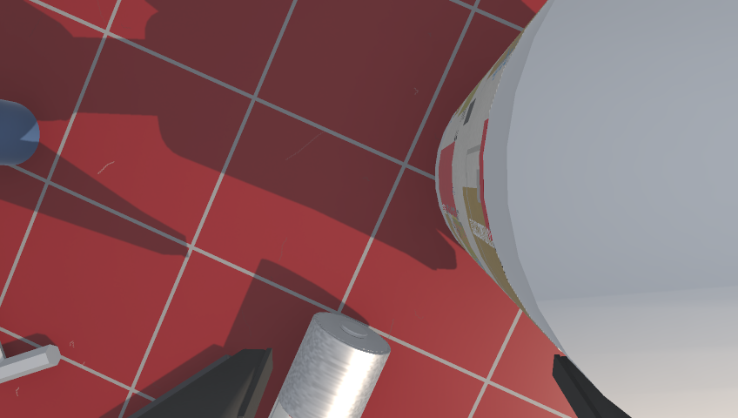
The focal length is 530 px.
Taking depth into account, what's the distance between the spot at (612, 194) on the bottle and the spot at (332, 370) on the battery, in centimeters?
11.7 cm
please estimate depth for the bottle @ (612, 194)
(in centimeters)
4.7 cm
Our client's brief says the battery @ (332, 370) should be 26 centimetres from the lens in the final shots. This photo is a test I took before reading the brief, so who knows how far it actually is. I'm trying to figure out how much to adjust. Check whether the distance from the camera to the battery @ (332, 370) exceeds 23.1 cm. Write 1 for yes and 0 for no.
0
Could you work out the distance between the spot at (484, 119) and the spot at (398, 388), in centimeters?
12.3 cm
